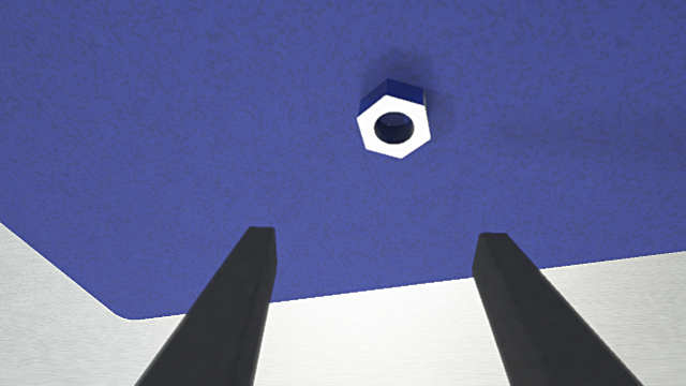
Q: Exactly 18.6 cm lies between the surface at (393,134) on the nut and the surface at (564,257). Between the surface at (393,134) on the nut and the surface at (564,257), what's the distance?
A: It's 18.6 cm, as stated.
